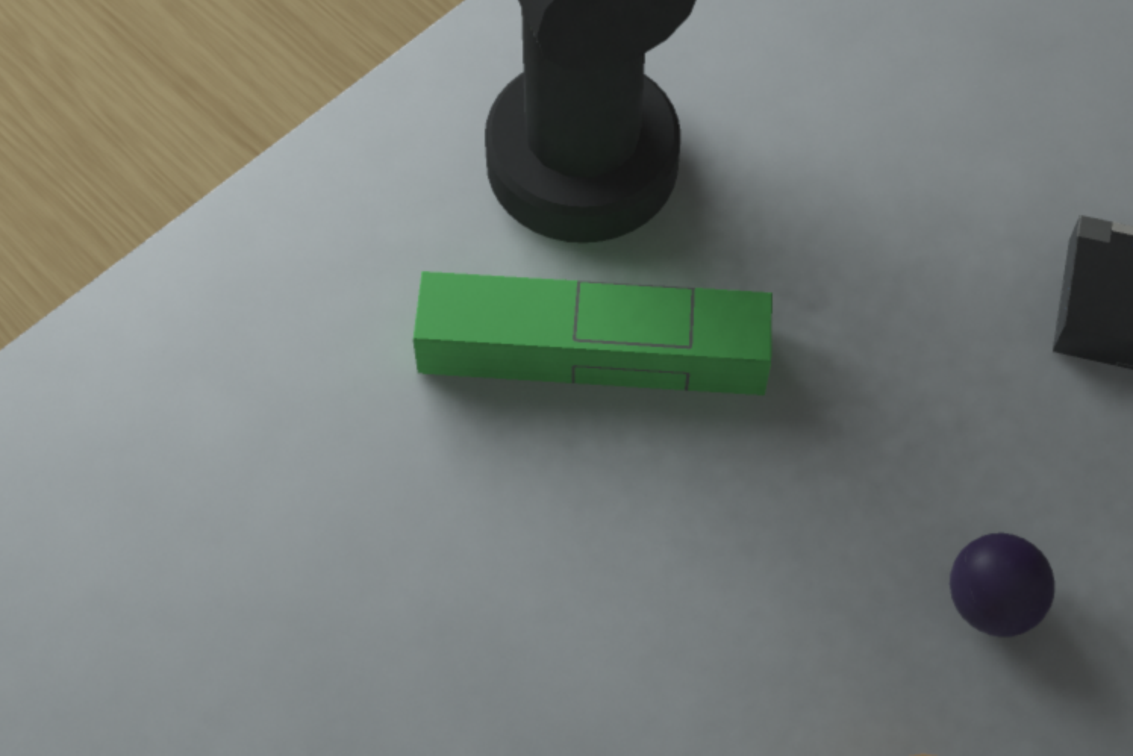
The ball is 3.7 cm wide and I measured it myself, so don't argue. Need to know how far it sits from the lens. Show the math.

Physical size = 3.7 cm (given)
Edges: (950, 585), (1053, 585)
Size in the image = 1053 - 950 = 103 px
Focal length ≈ 1900 px
Depth = focal length × physical size / size in the image = 1900 × 3.7 / 103 = 68.3 cm
